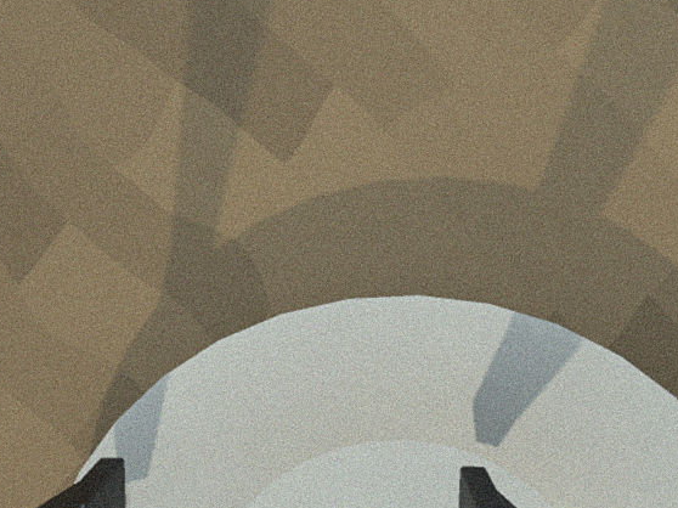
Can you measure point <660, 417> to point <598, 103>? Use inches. 2.9 inches
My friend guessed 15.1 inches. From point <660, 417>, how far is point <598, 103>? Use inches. 2.9 inches
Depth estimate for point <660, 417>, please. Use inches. 5.1 inches
